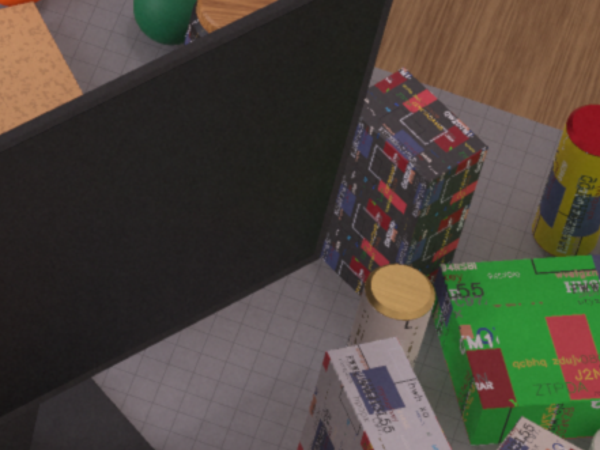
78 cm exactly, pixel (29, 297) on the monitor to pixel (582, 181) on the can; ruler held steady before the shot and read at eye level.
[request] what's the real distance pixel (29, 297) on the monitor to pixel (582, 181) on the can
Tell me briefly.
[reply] Based on your figure, 78 cm.
